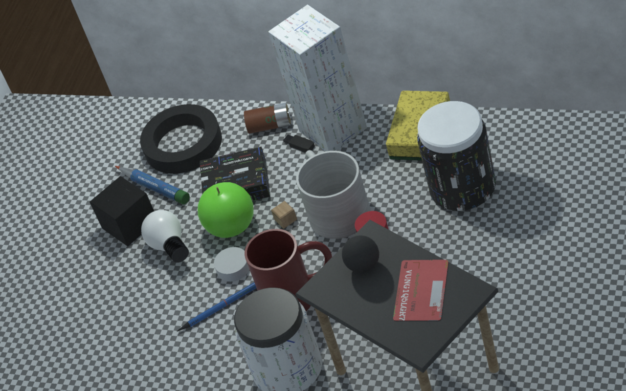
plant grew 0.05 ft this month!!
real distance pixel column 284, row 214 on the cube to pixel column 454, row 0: 1.7 ft.
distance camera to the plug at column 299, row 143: 7 ft.
